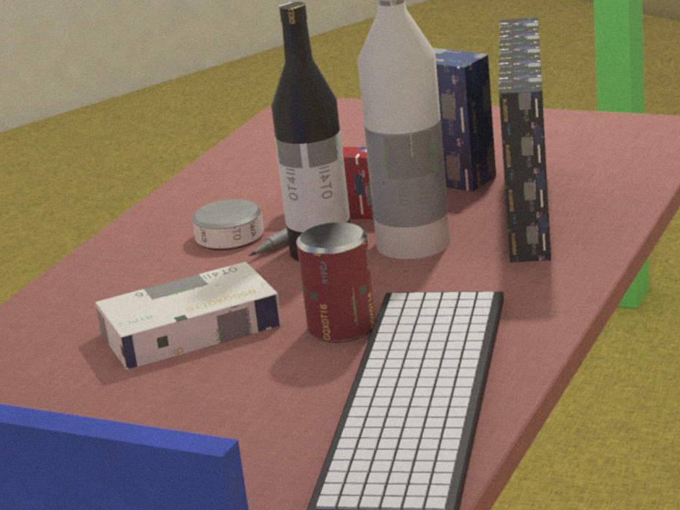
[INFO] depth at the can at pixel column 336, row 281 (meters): 1.6
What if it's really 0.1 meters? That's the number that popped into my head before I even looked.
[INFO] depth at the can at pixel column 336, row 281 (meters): 1.6
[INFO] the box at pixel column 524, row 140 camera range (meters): 1.8
